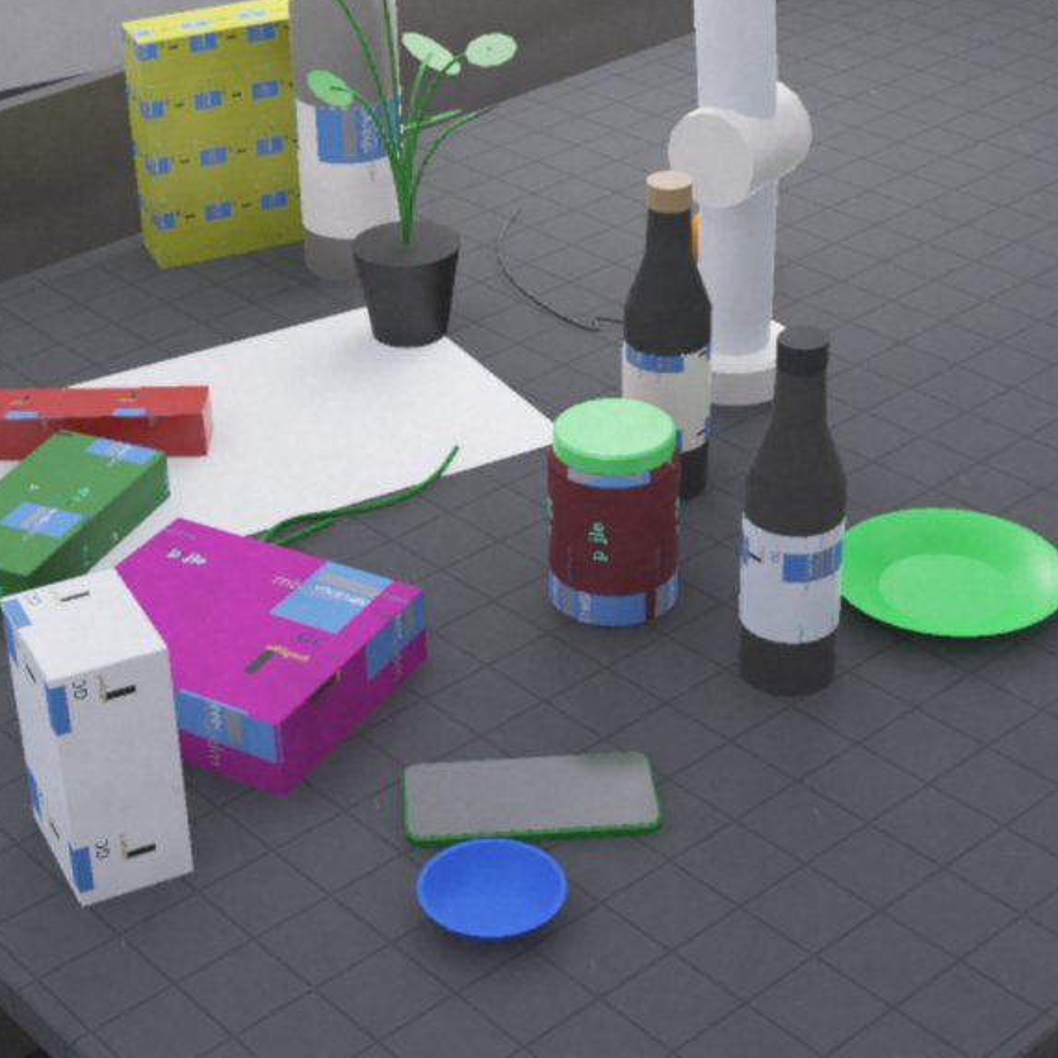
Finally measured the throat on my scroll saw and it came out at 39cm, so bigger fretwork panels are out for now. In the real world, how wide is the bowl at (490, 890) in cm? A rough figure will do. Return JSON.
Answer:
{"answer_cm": 8}
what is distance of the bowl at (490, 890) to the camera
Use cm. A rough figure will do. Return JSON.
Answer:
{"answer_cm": 127}
